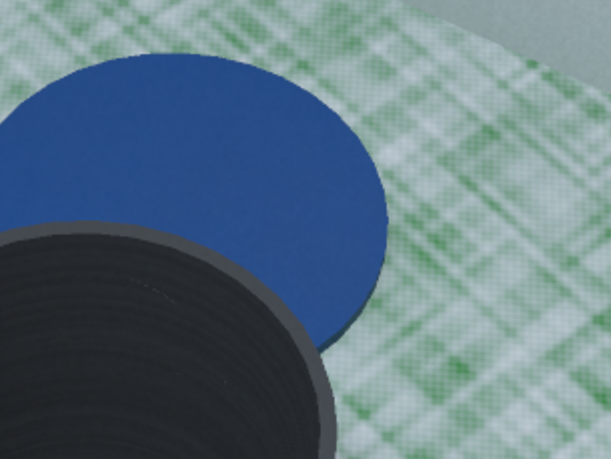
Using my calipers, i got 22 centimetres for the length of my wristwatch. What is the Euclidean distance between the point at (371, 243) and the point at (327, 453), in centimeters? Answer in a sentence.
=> The direct distance between the point at (371, 243) and the point at (327, 453) works out to 15.1 centimetres.
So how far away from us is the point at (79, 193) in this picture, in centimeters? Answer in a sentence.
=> The camera is separated from the point at (79, 193) by 62.2 centimetres.
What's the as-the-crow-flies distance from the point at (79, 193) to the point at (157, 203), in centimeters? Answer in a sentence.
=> The straight-line distance between the point at (79, 193) and the point at (157, 203) is 1.8 centimetres.
